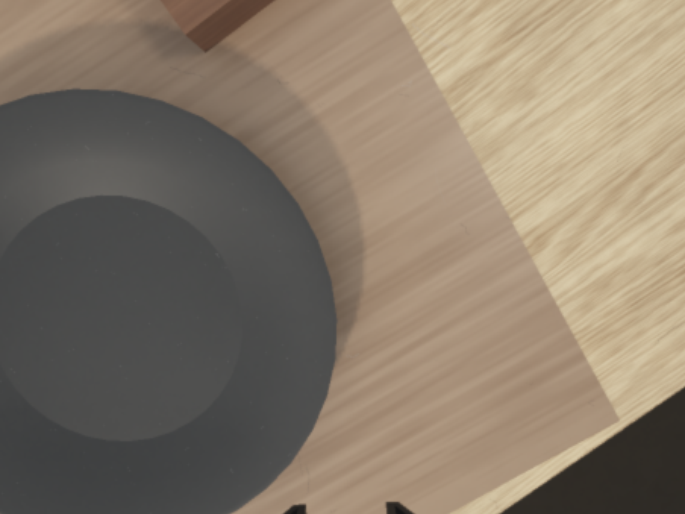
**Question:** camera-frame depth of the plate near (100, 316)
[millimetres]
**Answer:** Roughly 293mm

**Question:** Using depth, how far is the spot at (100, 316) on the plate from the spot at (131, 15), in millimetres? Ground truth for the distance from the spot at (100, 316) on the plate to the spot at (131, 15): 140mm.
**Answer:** 140mm

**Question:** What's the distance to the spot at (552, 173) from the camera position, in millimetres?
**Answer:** Roughly 290mm

